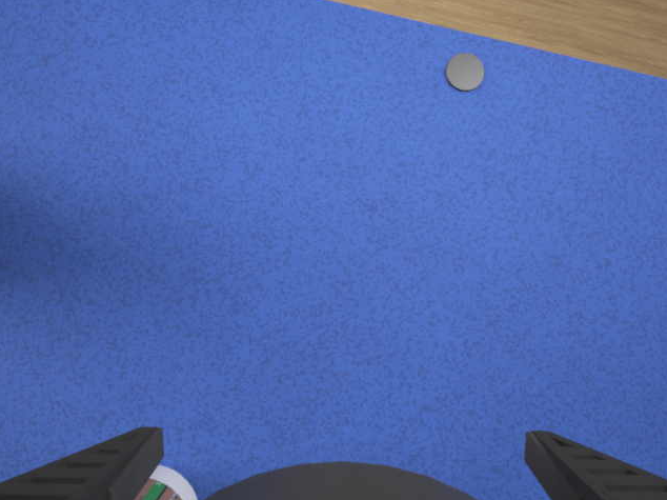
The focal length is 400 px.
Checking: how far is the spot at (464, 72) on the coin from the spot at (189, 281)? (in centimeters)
21.6 cm
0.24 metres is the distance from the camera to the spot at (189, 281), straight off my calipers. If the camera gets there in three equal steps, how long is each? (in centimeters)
8 cm
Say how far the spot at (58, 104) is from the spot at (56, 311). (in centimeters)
12.4 cm
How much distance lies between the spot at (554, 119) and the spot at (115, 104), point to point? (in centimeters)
27.6 cm
